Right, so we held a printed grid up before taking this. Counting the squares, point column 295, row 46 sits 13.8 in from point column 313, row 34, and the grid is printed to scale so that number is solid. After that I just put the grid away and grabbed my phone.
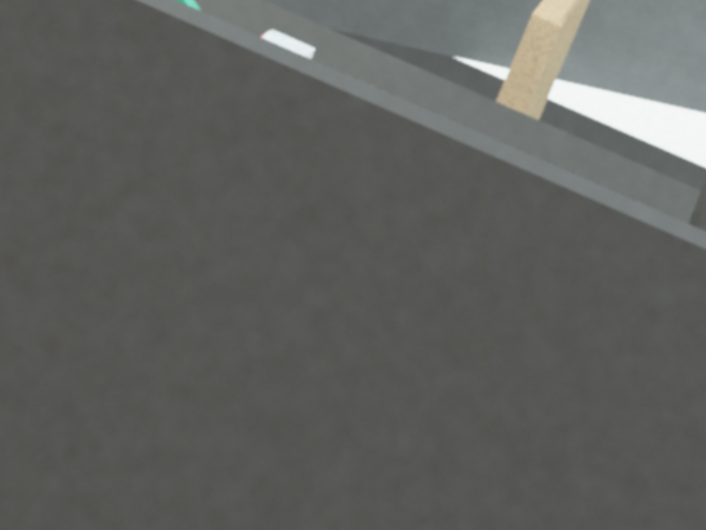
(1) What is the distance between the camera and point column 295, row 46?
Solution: 62.2 in.
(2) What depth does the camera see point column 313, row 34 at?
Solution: 75.9 in.
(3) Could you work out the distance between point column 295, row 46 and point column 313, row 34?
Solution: 13.8 in.
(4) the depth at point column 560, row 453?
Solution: 27.2 in.
